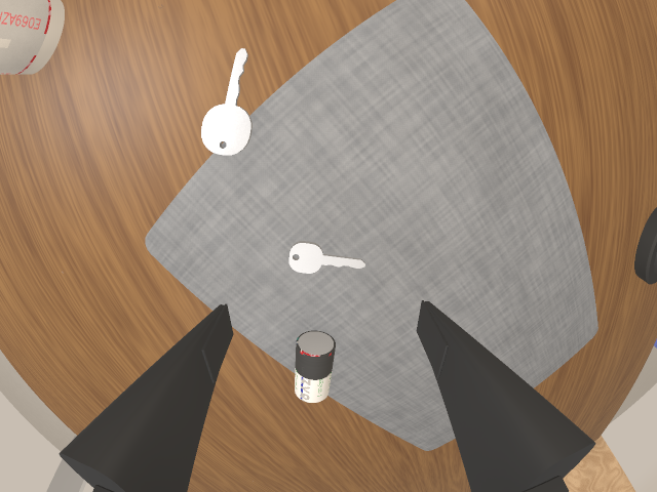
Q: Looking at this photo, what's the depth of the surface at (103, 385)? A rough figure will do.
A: 23 cm from the camera.
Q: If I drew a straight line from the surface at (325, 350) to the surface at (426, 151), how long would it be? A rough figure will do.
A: They're about 13 cm apart.
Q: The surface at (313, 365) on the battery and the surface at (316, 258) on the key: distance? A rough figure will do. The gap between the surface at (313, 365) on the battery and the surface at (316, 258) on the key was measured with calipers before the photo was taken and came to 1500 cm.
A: Roughly 7 cm. The 1500 cm figure must have the wrong number or unit.
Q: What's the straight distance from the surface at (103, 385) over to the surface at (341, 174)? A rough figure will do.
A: Roughly 32 cm.
